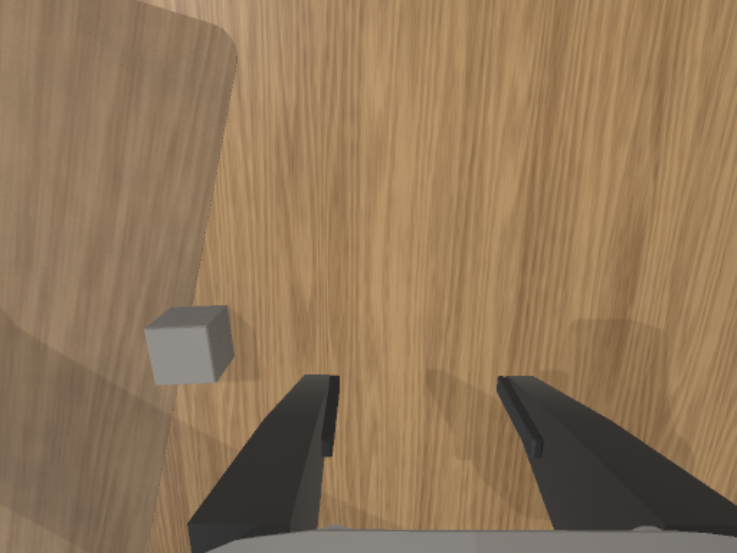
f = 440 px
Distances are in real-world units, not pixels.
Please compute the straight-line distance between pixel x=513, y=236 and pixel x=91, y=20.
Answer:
~187 mm
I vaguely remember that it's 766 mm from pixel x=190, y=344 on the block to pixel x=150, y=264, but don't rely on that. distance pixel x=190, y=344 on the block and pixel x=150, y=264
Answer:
~45 mm
